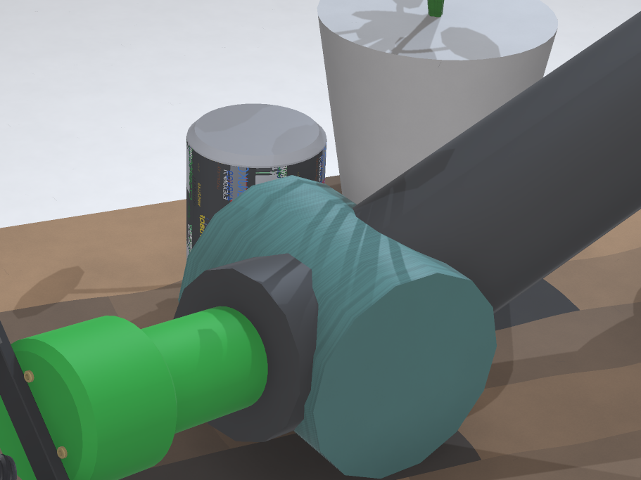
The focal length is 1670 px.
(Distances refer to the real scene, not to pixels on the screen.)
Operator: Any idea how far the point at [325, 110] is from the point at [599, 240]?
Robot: 2070 mm.
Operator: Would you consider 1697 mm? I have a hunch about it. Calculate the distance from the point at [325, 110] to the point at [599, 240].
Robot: 2070 mm.
